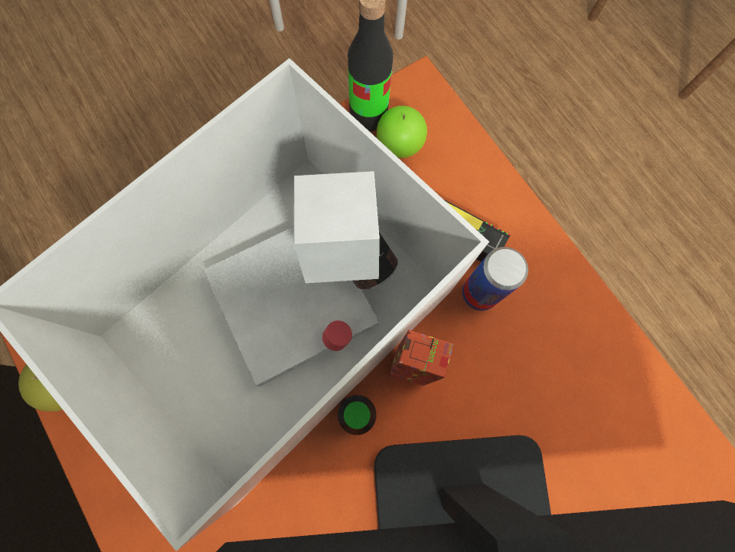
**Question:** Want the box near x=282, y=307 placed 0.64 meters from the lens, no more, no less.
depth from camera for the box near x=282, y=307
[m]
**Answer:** ~0.673 meters

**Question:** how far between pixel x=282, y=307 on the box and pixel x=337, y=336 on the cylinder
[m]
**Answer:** ~0.092 meters

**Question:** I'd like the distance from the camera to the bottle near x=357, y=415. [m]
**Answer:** ~0.563 meters

